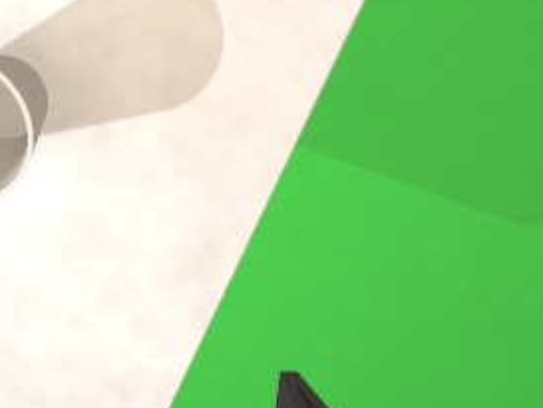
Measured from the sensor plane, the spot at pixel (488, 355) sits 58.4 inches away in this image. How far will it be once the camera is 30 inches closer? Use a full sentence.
Going by the figure you gave, it's 28.4 inches.
